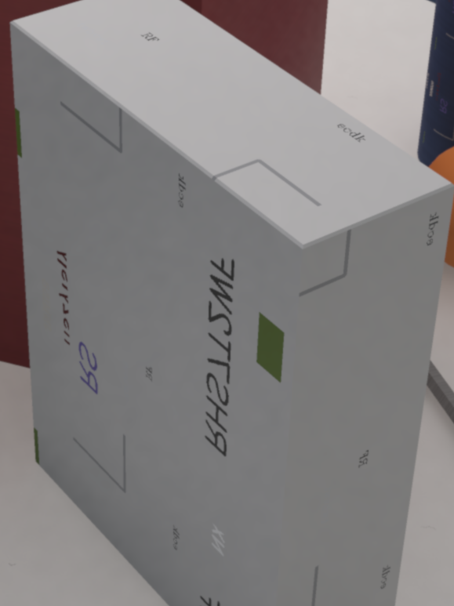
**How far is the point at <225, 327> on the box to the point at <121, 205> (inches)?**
2.4

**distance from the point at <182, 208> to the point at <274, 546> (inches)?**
4.7

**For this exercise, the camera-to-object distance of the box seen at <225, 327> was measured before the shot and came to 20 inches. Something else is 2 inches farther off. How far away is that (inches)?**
22

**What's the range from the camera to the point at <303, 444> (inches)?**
19.9

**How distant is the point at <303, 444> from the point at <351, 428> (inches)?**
0.8

